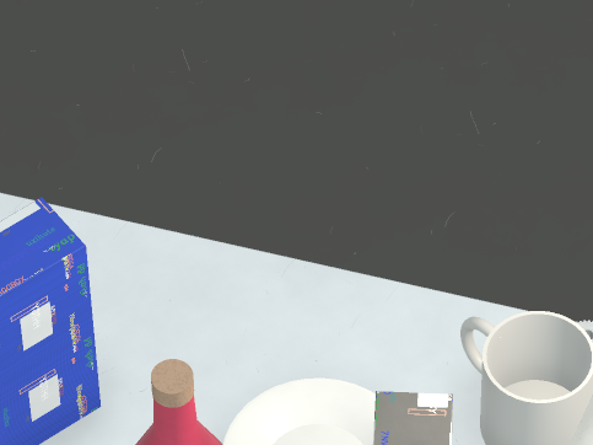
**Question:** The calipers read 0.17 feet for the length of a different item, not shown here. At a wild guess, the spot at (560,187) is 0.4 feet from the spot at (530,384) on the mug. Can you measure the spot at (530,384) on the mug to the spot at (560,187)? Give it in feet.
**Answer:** 3.6 feet

